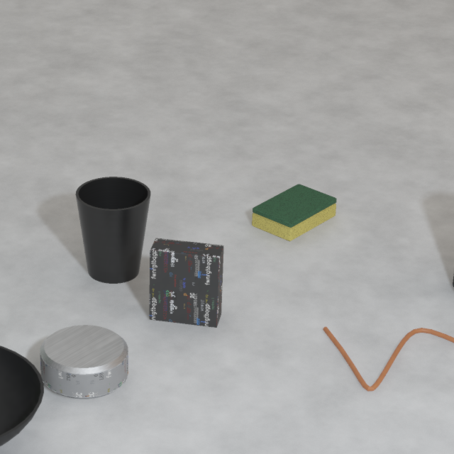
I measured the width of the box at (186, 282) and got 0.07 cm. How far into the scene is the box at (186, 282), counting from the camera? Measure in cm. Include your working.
0.07 cm can't be right, so I'll go by the picture.
True size ≈ 7.5 cm
Endpoints: (149, 278), (222, 286)
Apparent size = √((222 - 149)² + (286 - 278)²) = 73 px
Focal length ≈ 1480 px
Distance = focal length × true size / apparent size = 1480 × 7.5 / 73 = 152.1 cm
